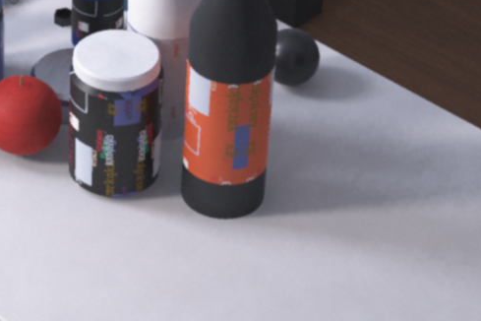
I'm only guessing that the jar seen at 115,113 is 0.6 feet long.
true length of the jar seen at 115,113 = 0.5 feet
